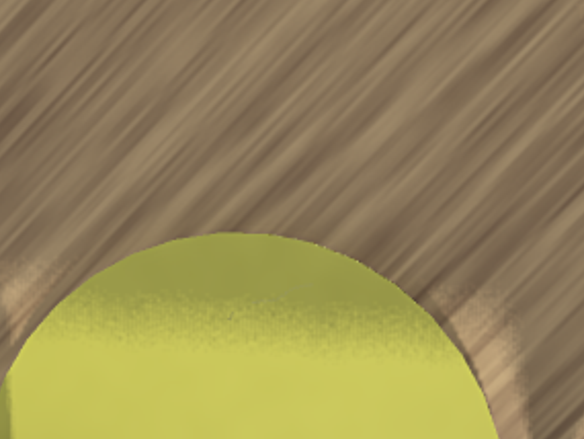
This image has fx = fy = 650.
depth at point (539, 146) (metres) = 0.12
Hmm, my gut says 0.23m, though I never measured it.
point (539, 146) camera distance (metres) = 0.12
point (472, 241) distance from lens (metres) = 0.121
